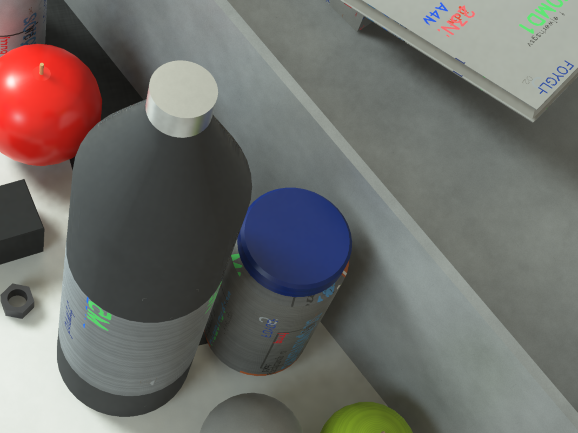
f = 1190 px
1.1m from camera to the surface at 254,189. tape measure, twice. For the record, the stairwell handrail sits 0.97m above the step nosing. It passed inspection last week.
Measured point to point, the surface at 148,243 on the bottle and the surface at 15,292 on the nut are 0.348m apart.
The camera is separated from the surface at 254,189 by 1.1m.
